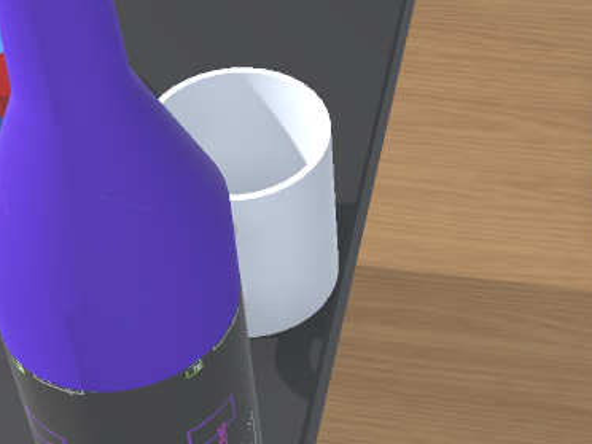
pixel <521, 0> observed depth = 214.8 centimeters
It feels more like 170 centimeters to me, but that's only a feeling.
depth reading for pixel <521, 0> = 214.8 centimeters
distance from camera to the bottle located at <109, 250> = 39.5 centimeters
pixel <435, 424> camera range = 164.6 centimeters
